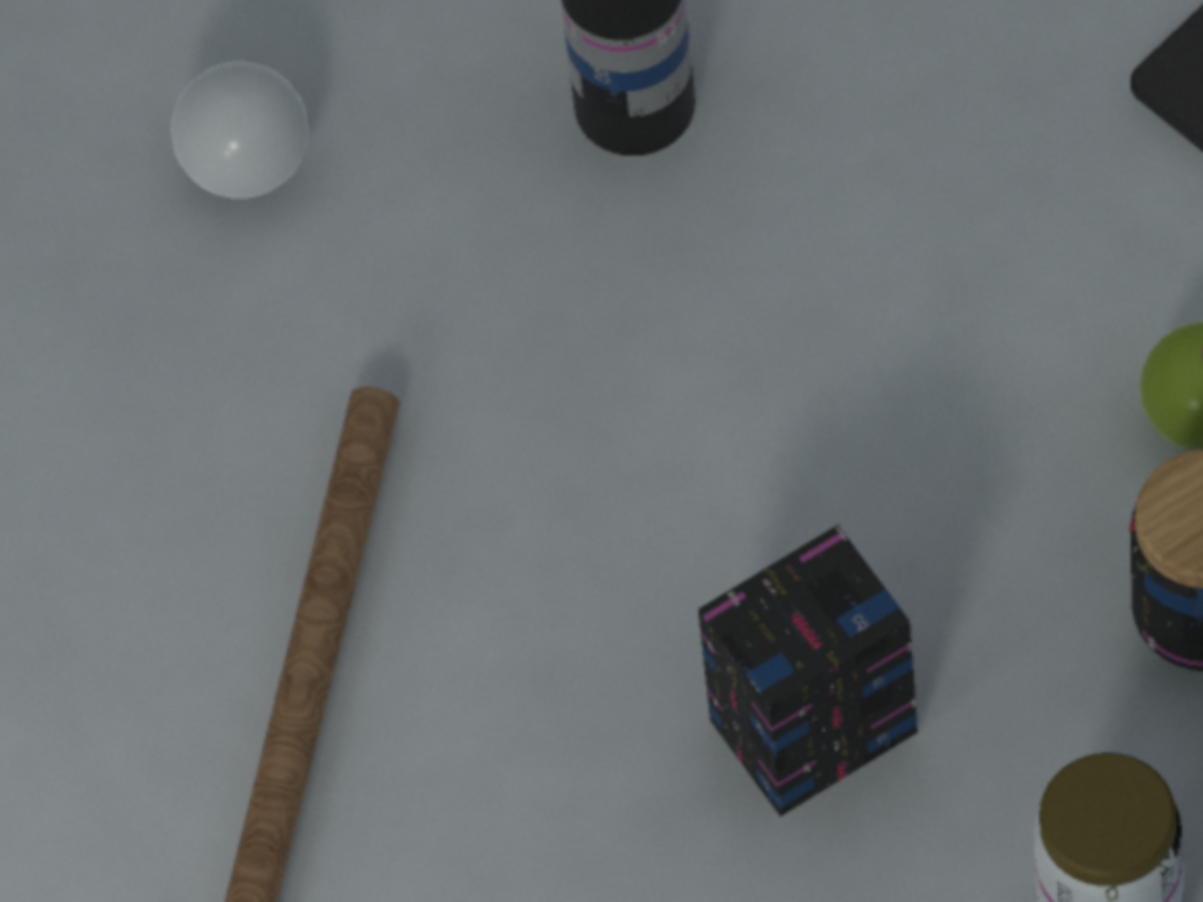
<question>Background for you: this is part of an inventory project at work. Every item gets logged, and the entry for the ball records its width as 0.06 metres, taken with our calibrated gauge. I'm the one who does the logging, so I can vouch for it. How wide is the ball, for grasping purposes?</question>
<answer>0.06 metres wide.</answer>
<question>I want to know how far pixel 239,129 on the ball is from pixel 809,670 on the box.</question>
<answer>It comes to 0.4 metres.</answer>
